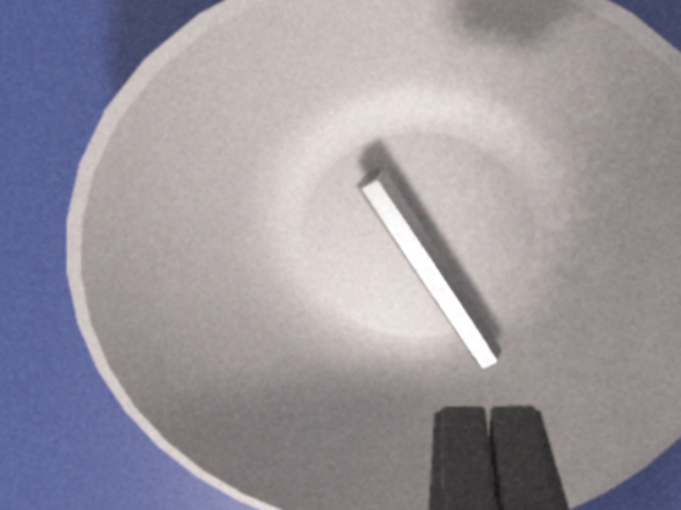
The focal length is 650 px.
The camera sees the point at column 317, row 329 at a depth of 0.202 m.
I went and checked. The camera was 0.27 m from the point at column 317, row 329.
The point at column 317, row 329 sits 0.27 m from the camera.
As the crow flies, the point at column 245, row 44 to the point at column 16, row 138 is 0.111 m.
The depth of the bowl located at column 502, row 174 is 0.228 m.
